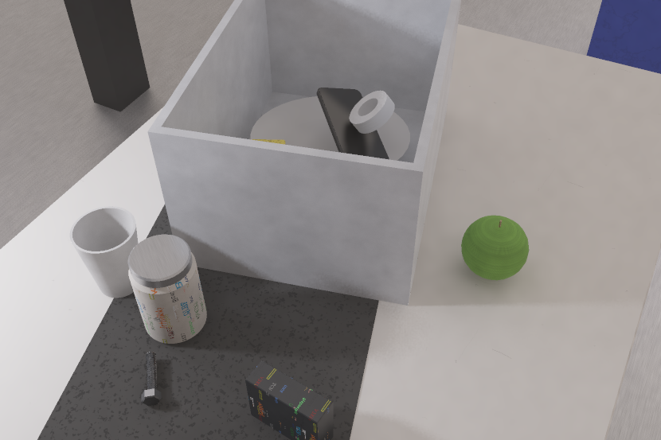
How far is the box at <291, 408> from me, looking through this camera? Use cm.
70.2 cm.
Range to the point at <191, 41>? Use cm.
283.6 cm.
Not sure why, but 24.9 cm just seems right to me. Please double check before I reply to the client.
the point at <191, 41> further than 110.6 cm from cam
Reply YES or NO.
YES.
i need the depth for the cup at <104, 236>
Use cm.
88.6 cm.
